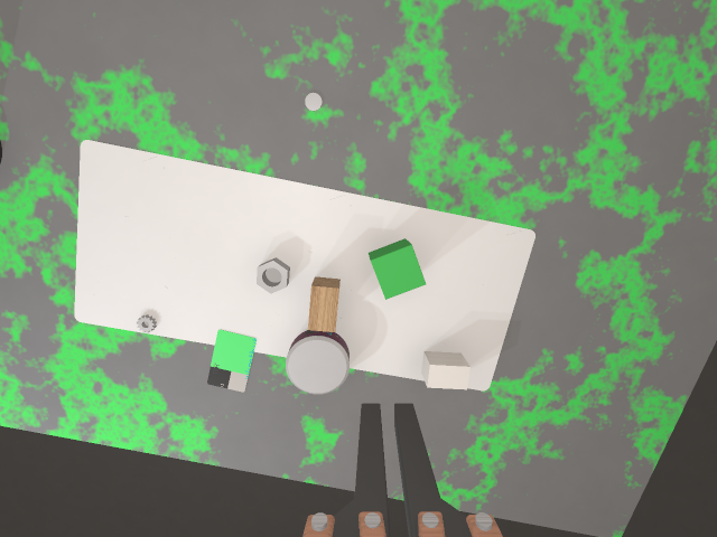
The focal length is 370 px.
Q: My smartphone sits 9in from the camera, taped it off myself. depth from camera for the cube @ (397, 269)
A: 17.3in.
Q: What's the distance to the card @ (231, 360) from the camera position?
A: 20.4in.
